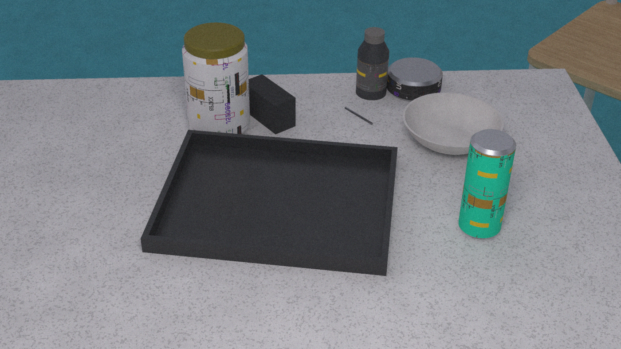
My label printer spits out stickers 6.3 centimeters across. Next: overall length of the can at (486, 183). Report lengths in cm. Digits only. 14
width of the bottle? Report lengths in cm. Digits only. 4.7
